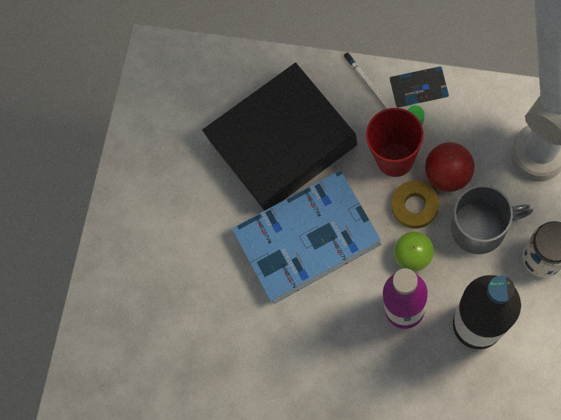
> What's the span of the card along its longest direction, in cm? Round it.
8 cm
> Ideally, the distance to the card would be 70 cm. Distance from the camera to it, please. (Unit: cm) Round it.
133 cm
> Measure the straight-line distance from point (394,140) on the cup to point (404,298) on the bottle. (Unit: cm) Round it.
33 cm
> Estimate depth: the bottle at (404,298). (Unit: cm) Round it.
106 cm
